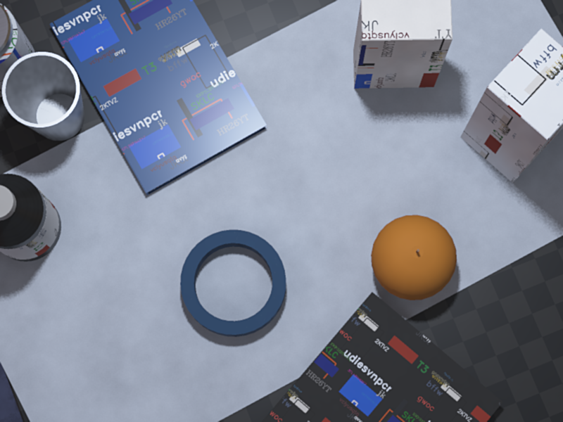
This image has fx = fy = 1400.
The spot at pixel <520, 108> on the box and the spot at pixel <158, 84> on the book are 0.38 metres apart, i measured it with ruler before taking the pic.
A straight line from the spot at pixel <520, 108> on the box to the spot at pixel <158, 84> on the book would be 0.38 metres long.
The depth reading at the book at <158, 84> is 1.38 metres.
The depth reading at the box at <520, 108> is 1.19 metres.
